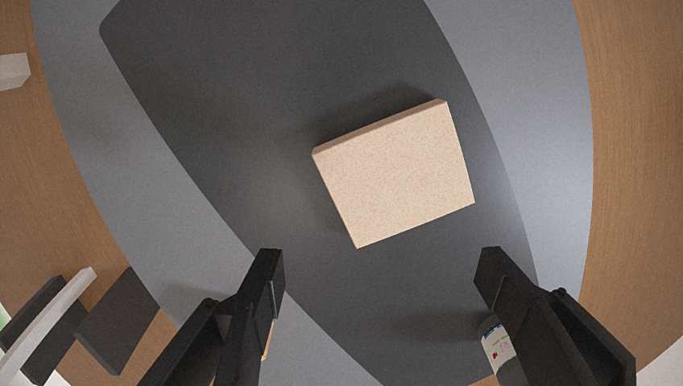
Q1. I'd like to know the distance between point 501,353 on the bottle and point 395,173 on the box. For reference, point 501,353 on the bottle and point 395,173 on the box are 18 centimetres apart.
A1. 18 centimetres

